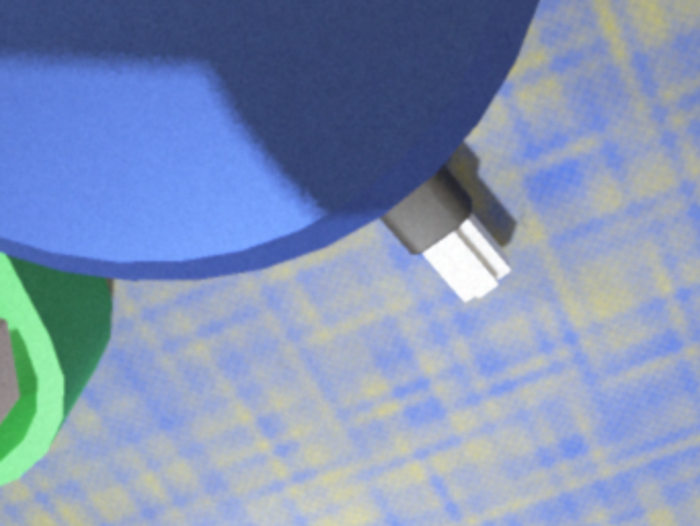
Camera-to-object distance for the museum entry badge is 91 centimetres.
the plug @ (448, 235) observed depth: 19.7 centimetres
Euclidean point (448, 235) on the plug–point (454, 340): 3.3 centimetres
